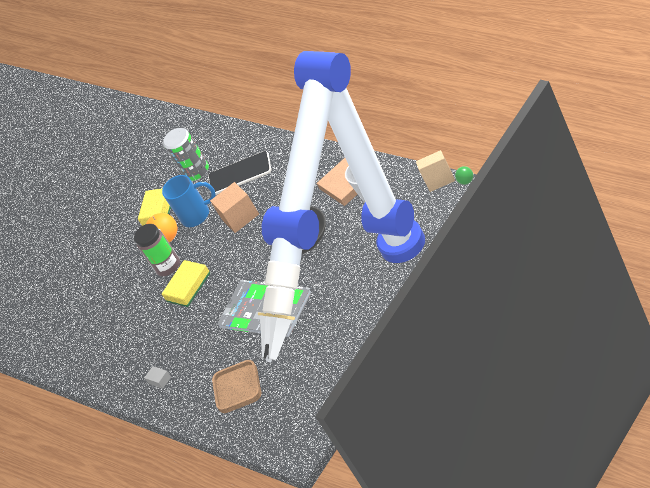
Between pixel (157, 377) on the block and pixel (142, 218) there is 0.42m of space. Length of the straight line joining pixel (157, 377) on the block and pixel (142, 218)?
0.42m
